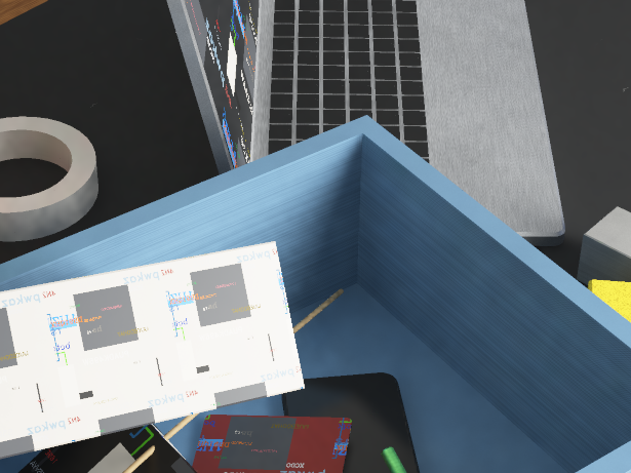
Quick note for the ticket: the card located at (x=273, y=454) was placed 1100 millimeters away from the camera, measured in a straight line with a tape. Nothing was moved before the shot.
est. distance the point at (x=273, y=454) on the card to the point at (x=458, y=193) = 217 millimeters
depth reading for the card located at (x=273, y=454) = 1100 millimeters
